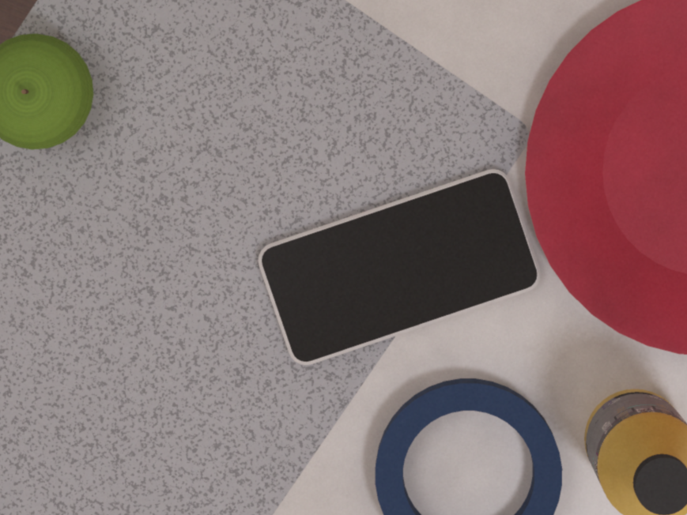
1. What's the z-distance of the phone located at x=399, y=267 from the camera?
~1.43 meters
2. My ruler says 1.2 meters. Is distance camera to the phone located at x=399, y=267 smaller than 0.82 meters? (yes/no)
No
